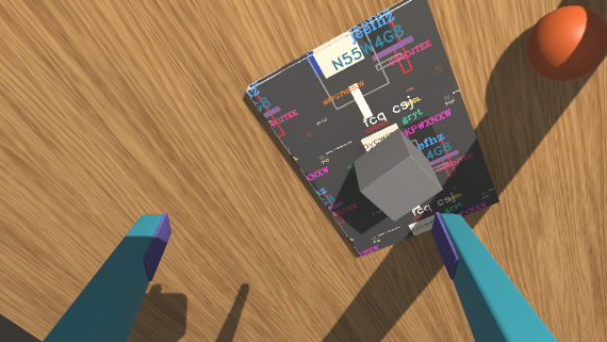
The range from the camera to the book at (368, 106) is 27.2 centimeters.
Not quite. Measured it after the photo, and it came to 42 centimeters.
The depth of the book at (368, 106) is 42 centimeters.
